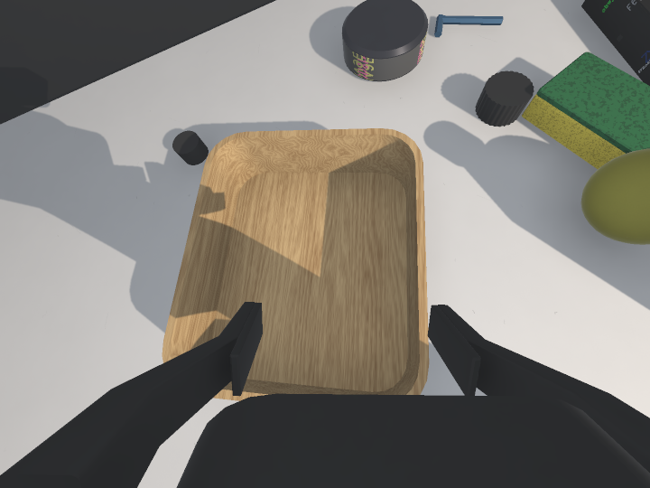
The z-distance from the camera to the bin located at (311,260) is 26 centimetres.
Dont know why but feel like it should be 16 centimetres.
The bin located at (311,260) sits 26 centimetres from the camera.
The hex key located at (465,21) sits 32 centimetres from the camera.
